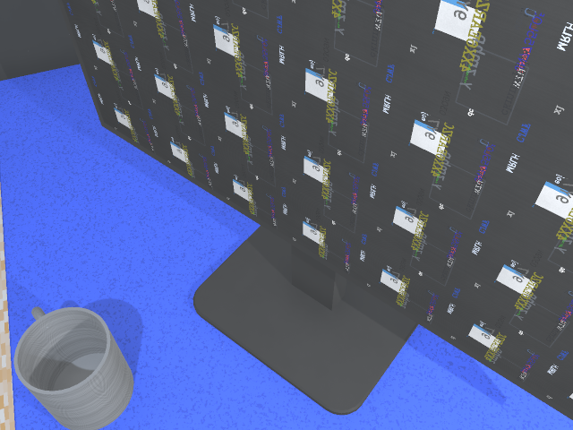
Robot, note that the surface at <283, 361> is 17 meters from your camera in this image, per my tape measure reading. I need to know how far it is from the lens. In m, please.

About 0.601 meters, going by the photo. Is 17 meters a typo?

